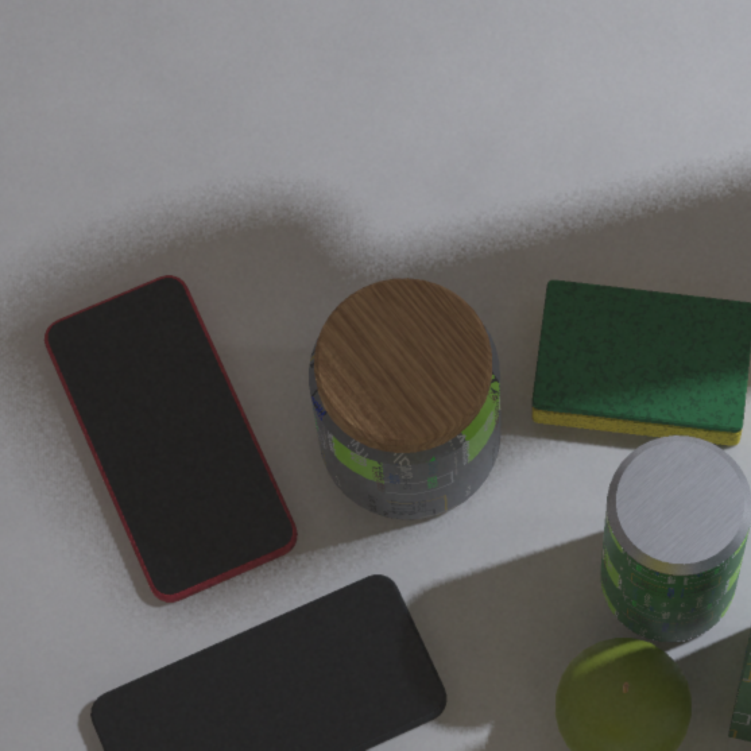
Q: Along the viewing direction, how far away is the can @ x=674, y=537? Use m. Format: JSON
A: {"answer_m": 1.44}
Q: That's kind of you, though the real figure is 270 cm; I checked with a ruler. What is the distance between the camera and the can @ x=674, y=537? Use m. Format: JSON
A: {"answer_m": 2.7}
